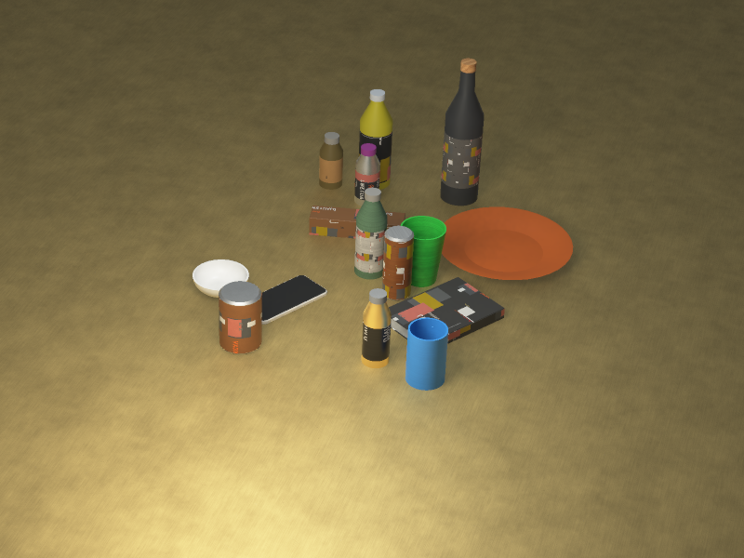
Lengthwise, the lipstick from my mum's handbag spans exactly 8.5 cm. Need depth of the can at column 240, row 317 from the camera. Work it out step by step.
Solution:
Physical span ~ 12.6 cm
Edges: (239, 281), (239, 353)
Span in pixels = 353 - 281 = 72 px
Focal length ~ 1720 px
Distance from the camera = focal length * physical span / span in pixels = 1720 * 12.6 / 72 = 301.0 cm
